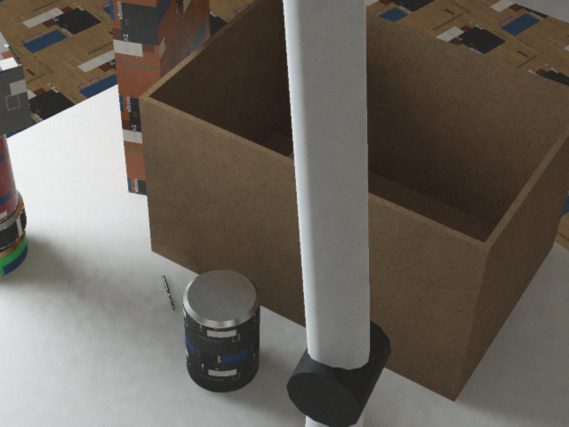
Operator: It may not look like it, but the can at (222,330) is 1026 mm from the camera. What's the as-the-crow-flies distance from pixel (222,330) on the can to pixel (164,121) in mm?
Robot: 218 mm.
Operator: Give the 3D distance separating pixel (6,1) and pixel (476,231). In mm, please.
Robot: 2038 mm.
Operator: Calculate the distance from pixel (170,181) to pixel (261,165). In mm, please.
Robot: 138 mm.
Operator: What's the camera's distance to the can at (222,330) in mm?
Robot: 1026 mm.
